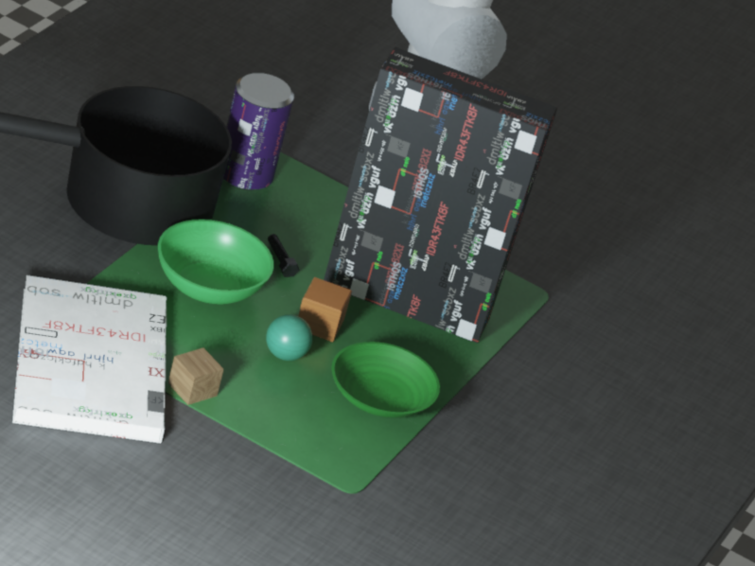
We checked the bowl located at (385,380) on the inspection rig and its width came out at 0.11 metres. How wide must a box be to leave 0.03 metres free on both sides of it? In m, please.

0.17

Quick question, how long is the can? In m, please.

0.13

